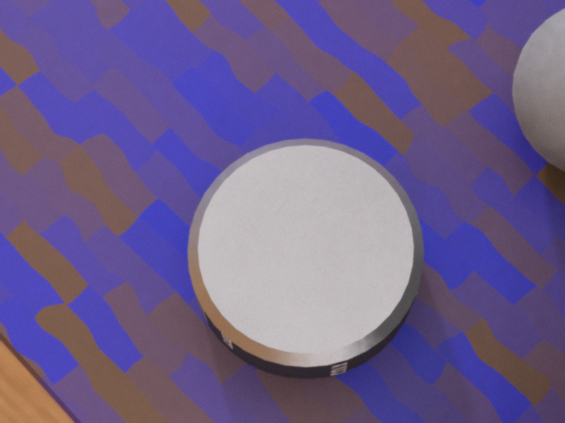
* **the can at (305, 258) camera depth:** 18.9 in
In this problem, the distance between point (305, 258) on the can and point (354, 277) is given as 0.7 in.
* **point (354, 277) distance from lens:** 17.9 in
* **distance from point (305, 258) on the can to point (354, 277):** 0.7 in
